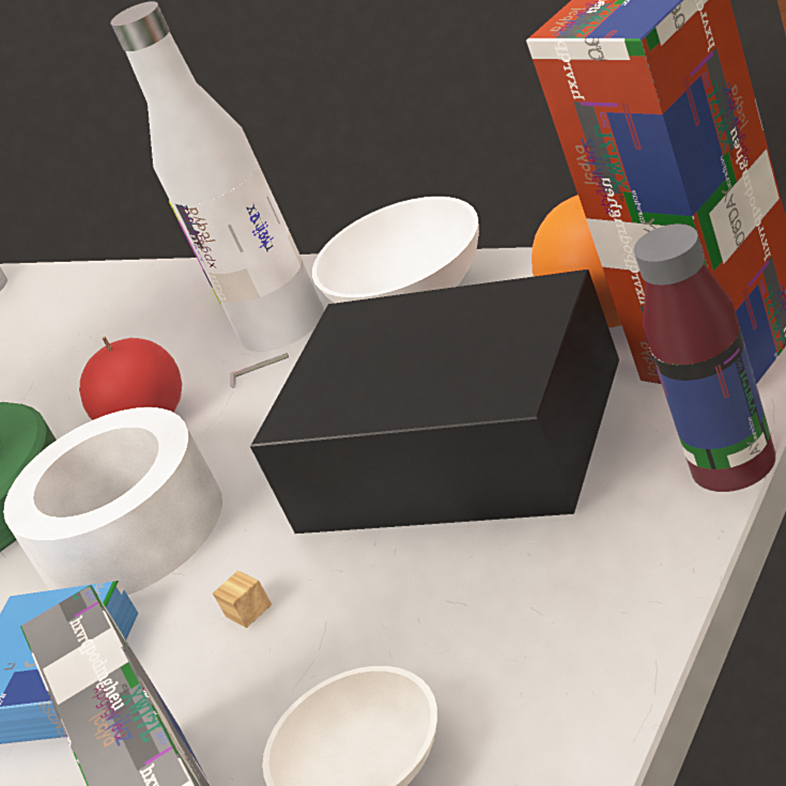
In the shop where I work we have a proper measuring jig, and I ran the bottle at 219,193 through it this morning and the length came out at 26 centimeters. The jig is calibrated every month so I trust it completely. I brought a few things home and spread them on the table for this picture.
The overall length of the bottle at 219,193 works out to 26 centimeters.
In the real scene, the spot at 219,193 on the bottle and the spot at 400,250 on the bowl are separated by 15.8 centimeters, point to point.
